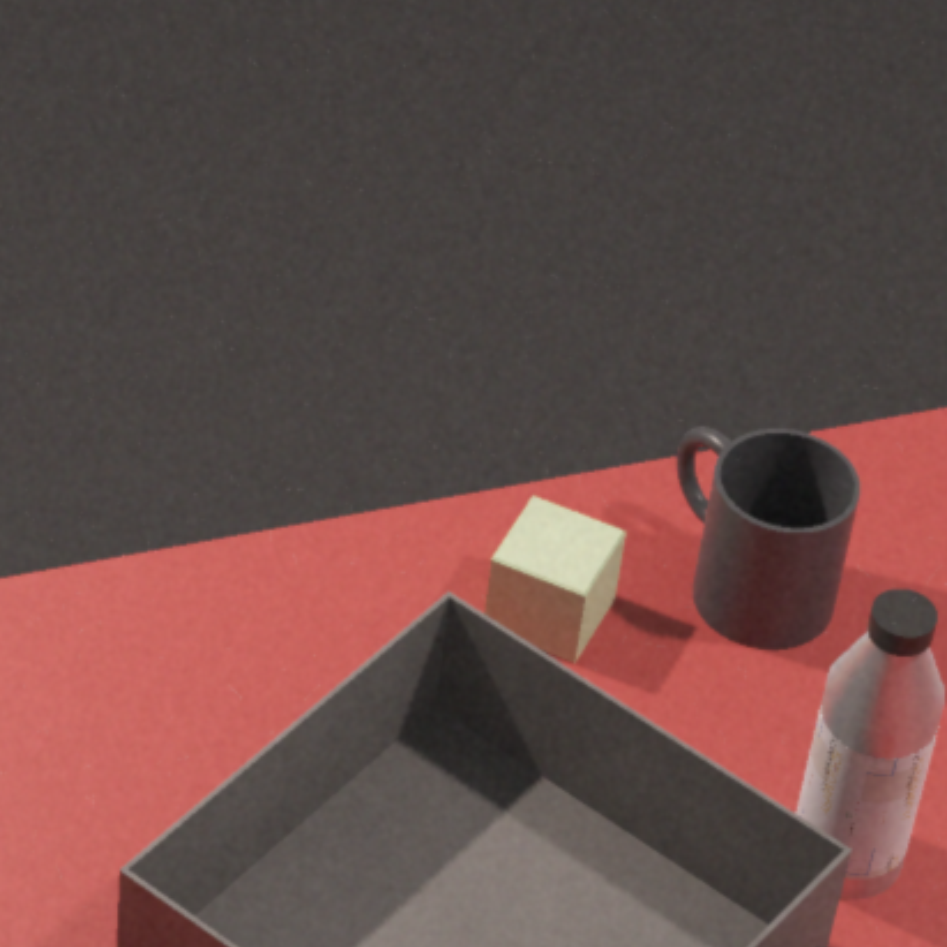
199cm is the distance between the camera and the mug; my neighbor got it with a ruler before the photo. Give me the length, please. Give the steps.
Distance from the camera ~ 199.0 cm (as stated)
Endpoints: (764, 648), (770, 430)
Span in the image = sqrt((770 - 764)**2 + (648 - 430)**2) = 218 px
Focal length ~ 4020 px
Physical span = distance from the camera * span in the image / focal length = 199.0 * 218 / 4020 = 10.8 cm
